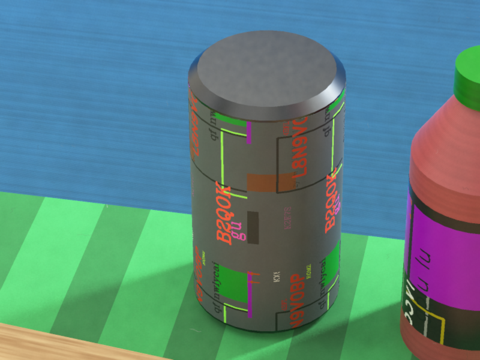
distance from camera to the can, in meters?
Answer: About 0.726 m.
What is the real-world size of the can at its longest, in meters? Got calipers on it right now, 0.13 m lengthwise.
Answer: That's given as 0.13 m.
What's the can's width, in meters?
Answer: 0.063 m
